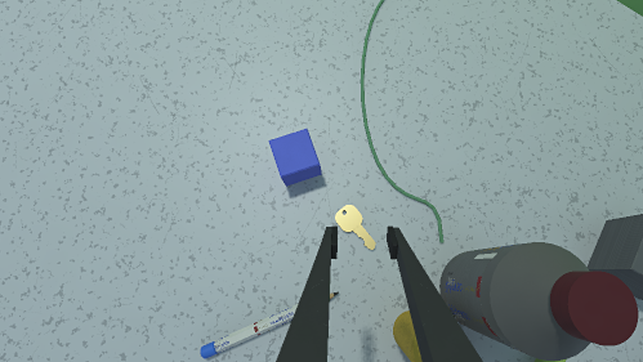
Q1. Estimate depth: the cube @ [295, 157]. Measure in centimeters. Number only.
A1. 27.4

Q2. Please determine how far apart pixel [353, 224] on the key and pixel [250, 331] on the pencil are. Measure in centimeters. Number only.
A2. 11.1

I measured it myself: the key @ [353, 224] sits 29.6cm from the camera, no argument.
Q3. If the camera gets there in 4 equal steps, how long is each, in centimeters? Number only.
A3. 7.4

